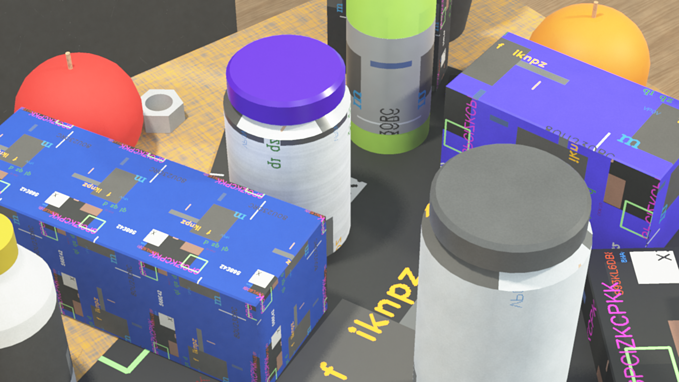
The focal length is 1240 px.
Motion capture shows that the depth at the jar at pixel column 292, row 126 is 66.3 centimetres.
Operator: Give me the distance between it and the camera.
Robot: The depth is 66.3 centimetres.
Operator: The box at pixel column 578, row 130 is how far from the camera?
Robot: That's 70.1 centimetres.
